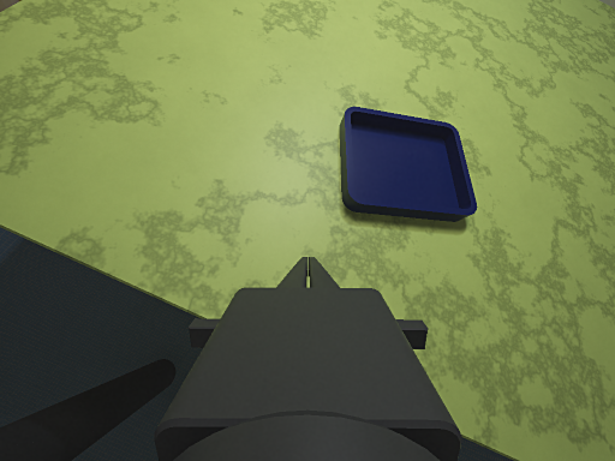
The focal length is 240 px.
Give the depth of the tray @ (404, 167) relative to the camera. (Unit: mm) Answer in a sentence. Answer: Seen from the camera, the tray @ (404, 167) lies at a depth of 286 millimetres.
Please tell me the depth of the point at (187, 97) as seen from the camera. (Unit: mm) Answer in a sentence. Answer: The camera is separated from the point at (187, 97) by 266 millimetres.
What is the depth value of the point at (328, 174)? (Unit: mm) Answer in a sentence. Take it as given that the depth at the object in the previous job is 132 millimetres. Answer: The point at (328, 174) has a depth from the camera of 266 millimetres.
